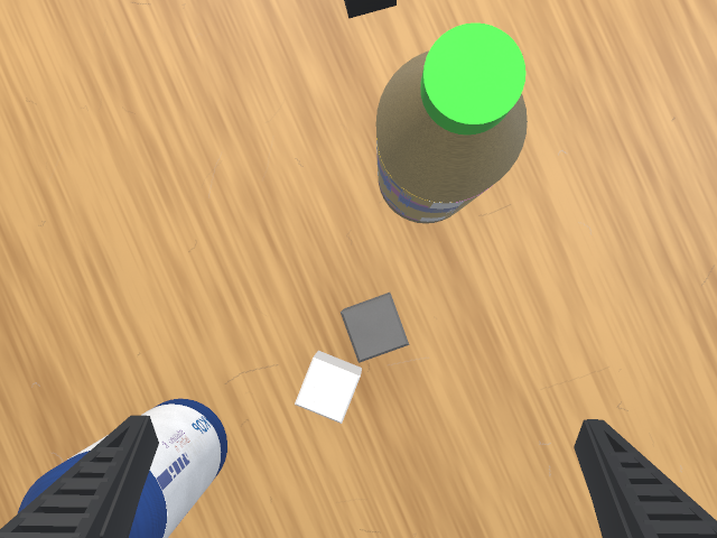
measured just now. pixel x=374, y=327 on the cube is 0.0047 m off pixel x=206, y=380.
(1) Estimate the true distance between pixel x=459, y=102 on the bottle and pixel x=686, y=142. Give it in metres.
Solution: 0.243 m
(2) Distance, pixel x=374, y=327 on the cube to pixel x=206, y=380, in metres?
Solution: It looks closer to 0.115 m, so I'd double-check that 0.0047 m.
